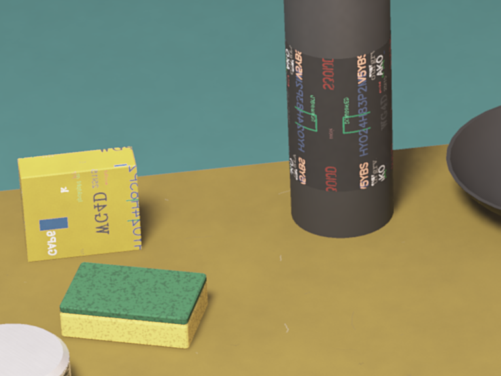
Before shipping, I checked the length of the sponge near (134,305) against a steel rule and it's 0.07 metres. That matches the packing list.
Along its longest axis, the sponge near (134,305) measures 0.07 metres.
